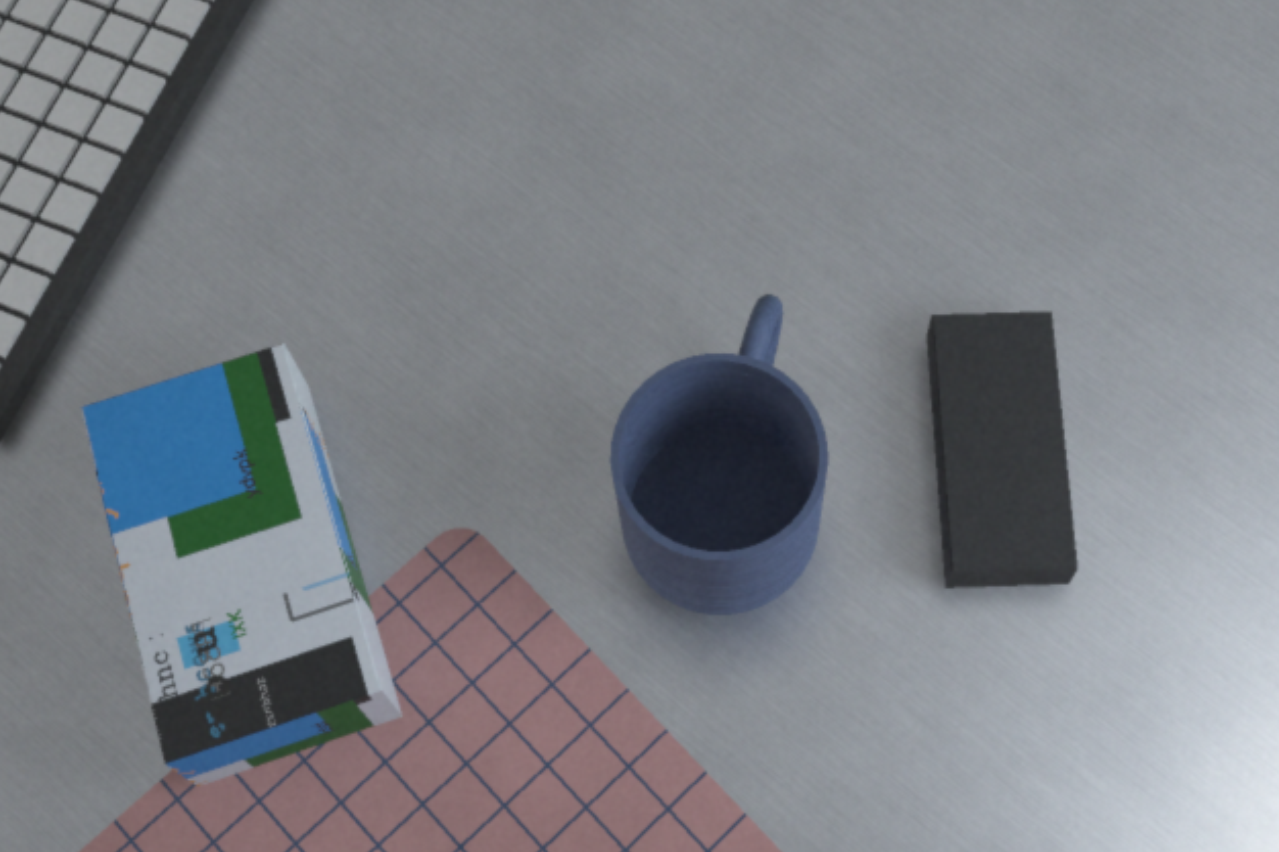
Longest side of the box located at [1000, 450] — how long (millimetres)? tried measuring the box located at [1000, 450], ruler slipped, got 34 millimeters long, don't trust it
105

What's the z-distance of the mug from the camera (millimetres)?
761

